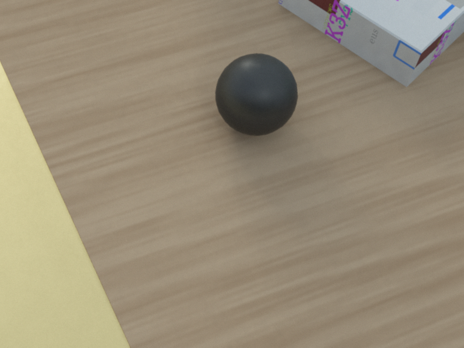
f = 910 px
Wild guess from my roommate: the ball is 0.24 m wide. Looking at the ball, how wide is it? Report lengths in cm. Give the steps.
Distance: about 43.2 cm
Edge pixels: (227, 65), (285, 123)
Span in the image = sqrt((285 - 227)^2 + (123 - 65)^2) = 82 px
Actual span = distance * span in the image / focal length = 43.2 * 82 / 910 = 3.9 cm
